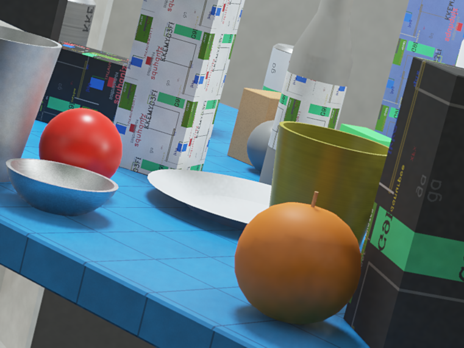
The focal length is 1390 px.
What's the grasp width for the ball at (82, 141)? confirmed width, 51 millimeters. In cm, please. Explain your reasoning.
Actual span ≈ 5.1 cm (as stated)
There's nothing to calculate: the width is 5.1 cm.
